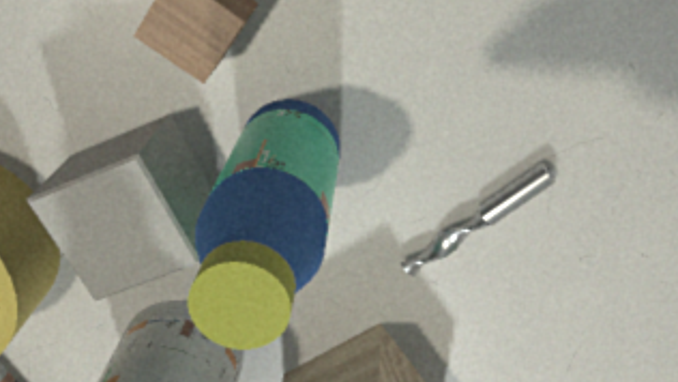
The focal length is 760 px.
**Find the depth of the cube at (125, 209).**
301 mm

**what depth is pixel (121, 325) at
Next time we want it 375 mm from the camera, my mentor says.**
384 mm

